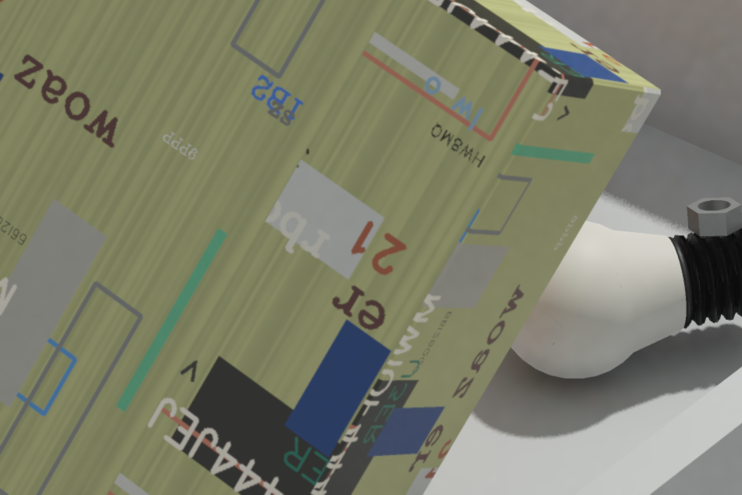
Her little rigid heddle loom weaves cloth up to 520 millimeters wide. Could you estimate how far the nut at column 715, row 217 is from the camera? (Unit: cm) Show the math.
Real size ≈ 1.5 cm
Edge pixels: (688, 218), (741, 216)
Apparent size = √((741 - 688)² + (218 - 216)²) = 53 px
Focal length ≈ 4150 px
Depth = focal length × real size / apparent size = 4150 × 1.5 / 53 = 117.5 cm
